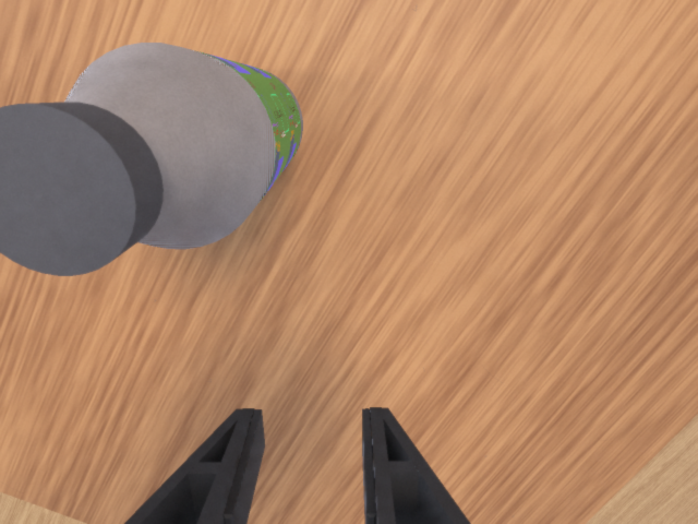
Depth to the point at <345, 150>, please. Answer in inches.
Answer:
The camera sees the point at <345, 150> at a depth of 10 in.
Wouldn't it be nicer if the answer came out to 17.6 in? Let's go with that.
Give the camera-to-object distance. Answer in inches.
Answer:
The distance from the camera to the point at <345, 150> is 10 in.
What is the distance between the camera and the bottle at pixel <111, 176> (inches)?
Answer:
Measured from the camera, the bottle at pixel <111, 176> is 3 in away.
